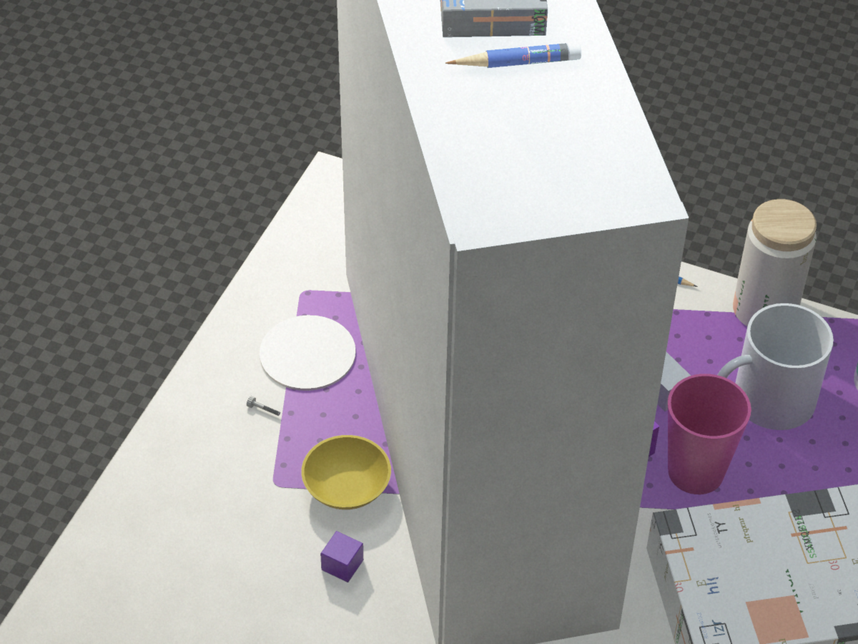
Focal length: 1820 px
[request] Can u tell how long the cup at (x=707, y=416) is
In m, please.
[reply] It's about 0.12 metres long.
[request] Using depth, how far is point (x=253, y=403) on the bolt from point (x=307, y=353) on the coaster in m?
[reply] About 0.09 metres.
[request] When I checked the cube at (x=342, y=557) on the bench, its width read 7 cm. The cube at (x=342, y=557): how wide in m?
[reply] 0.07 metres wide.
